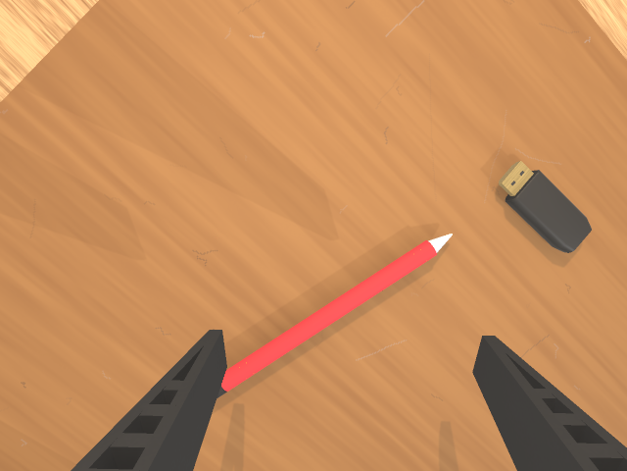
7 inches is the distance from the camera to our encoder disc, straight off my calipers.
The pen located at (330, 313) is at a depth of 6 inches.
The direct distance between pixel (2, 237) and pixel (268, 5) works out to 6 inches.
